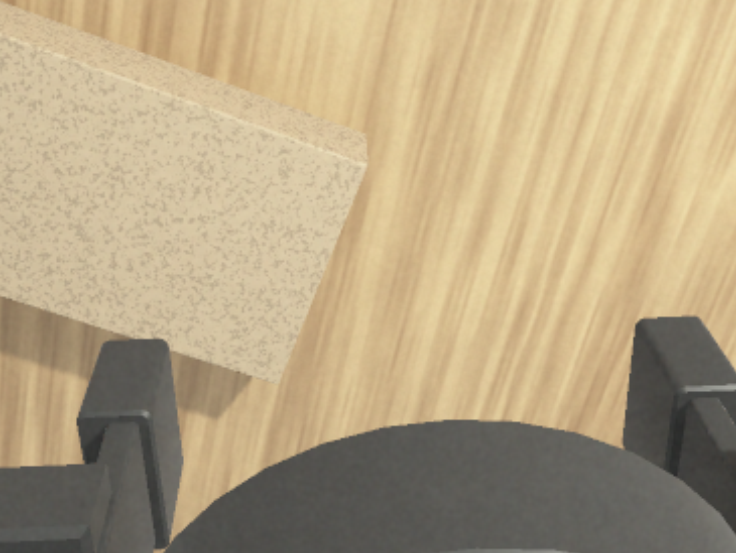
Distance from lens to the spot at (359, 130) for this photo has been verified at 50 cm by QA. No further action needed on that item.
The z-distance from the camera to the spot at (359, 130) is 50 cm.
